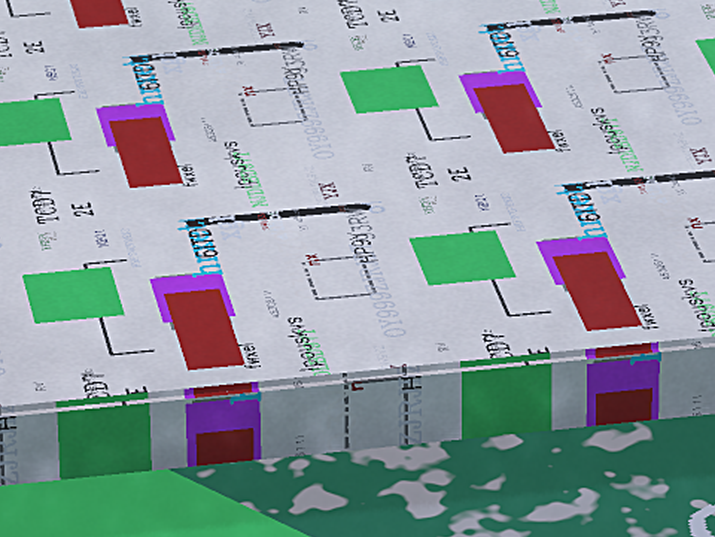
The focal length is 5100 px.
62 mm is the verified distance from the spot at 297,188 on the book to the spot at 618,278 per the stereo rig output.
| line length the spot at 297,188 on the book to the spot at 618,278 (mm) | 62 |
